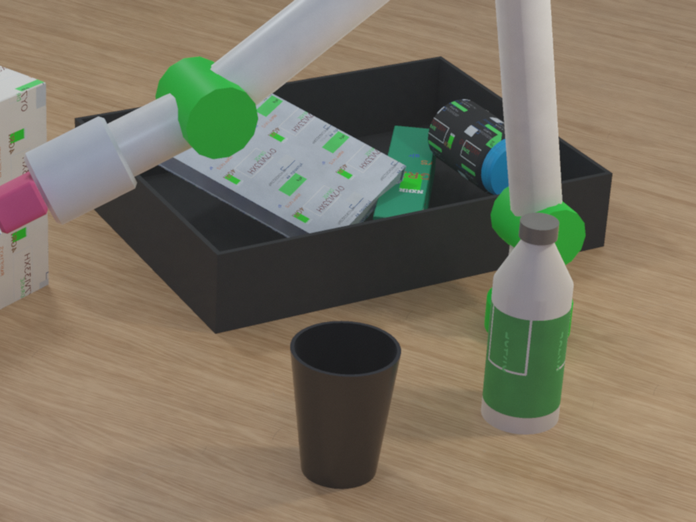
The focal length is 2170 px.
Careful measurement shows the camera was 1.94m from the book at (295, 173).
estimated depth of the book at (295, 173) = 1.94m
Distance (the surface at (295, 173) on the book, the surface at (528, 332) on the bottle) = 0.36m
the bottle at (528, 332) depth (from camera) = 1.66m
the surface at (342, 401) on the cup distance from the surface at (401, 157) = 0.5m
